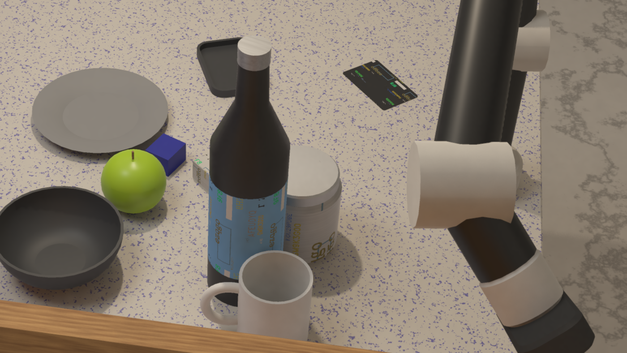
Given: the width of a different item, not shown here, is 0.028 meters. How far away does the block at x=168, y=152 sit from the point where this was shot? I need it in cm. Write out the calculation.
Physical span ~ 3.9 cm
Edges: (157, 139), (180, 164)
Span in the image = sqrt((180 - 157)**2 + (164 - 139)**2) = 34 px
Focal length ~ 1350 px
Distance from the camera = focal length * physical span / span in the image = 1350 * 3.9 / 34 = 154.9 cm
